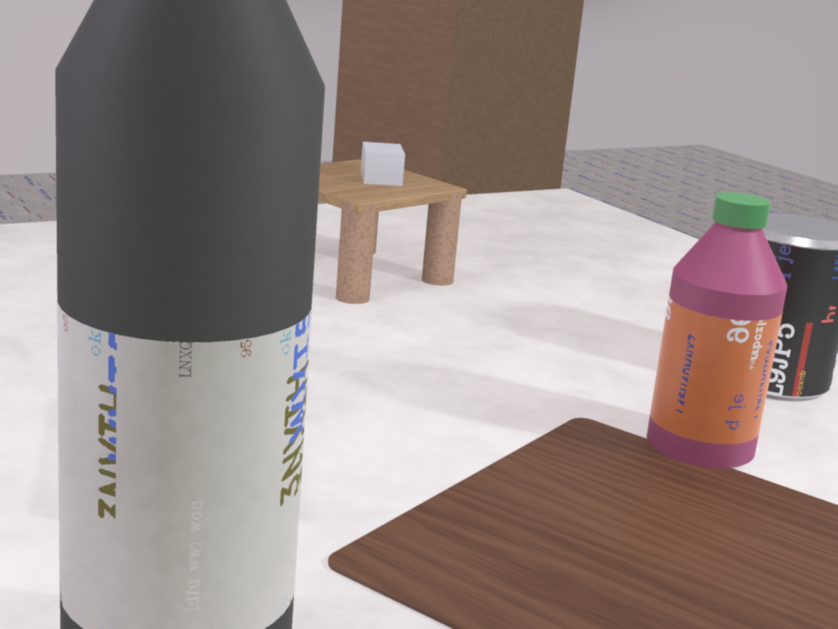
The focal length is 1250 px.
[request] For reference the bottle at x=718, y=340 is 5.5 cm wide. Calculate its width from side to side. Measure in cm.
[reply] 5.5
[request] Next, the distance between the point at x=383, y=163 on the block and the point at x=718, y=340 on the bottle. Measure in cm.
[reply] 32.5
